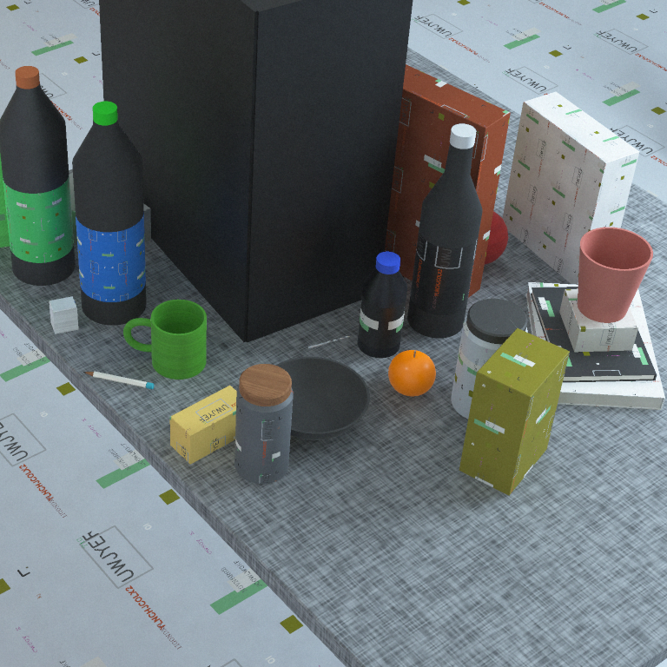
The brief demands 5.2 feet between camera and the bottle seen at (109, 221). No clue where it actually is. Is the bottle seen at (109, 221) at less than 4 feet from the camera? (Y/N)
N
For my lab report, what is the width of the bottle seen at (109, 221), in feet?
0.3
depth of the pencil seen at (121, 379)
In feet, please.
5.9
